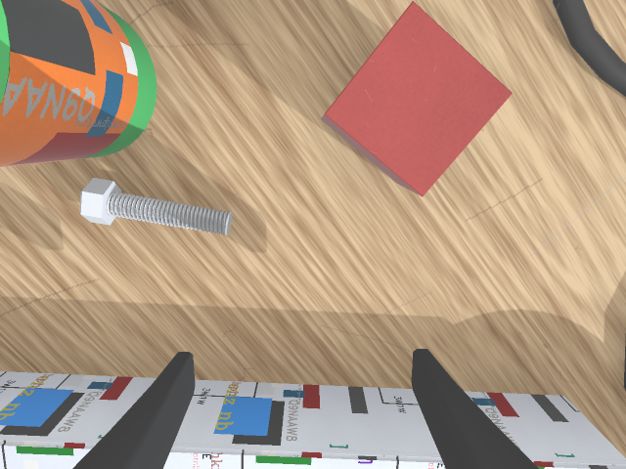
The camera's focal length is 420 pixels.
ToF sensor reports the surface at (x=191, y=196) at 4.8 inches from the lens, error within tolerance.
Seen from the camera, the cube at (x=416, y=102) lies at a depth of 3.5 inches.
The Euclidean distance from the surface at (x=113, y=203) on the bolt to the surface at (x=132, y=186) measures 0.4 inches.
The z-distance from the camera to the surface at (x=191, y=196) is 4.8 inches.
